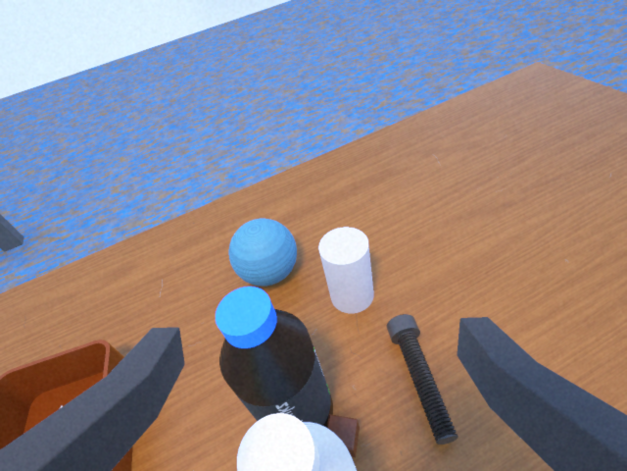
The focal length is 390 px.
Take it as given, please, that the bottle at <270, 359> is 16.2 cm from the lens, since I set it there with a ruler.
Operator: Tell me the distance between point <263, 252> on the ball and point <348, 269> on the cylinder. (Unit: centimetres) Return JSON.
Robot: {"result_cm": 6.6}
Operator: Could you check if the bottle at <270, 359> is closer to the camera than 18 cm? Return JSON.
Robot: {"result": true}
